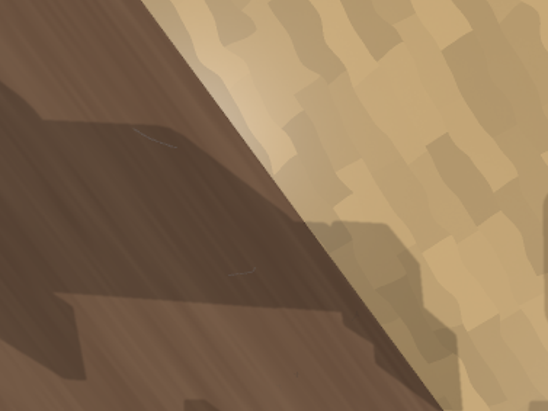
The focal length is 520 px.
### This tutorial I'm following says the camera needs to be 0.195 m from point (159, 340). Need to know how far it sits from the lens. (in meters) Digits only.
0.168

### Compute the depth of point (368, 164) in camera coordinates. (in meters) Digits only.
0.154

